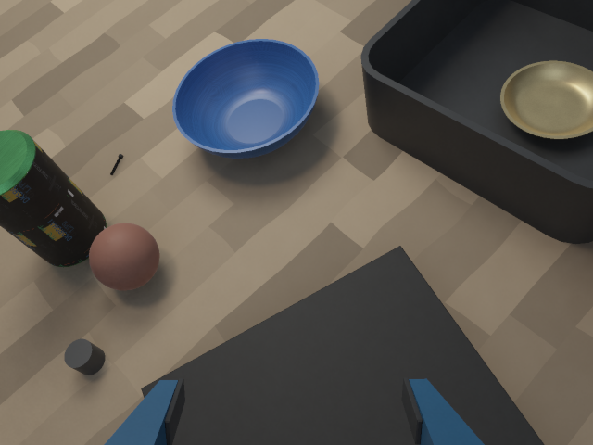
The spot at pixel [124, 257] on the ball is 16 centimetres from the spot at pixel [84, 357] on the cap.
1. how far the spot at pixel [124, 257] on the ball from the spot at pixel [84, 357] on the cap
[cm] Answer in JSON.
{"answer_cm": 16}
